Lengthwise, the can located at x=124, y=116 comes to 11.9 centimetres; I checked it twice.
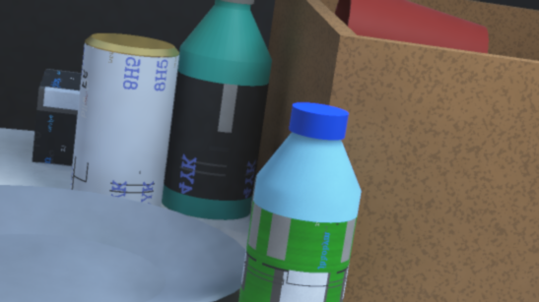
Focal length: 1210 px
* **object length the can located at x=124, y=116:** 11.9 centimetres
